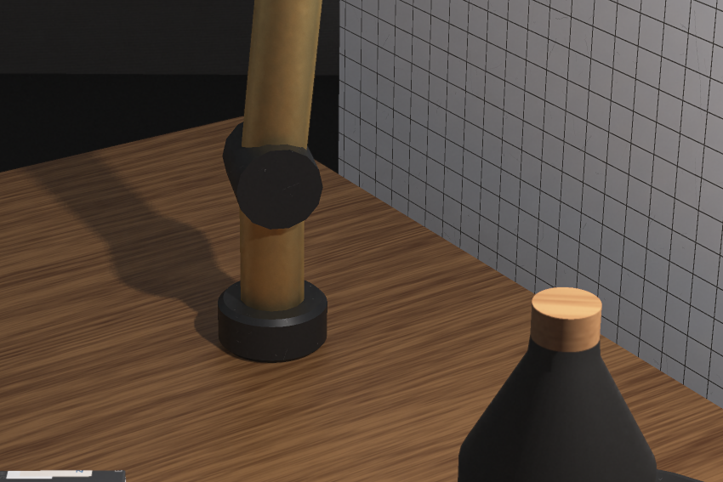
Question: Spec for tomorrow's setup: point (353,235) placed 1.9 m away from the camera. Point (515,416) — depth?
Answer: 0.895 m.

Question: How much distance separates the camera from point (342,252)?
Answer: 1.651 m.

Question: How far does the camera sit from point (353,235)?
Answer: 1.68 m.

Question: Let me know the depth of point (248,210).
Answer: 1.432 m.

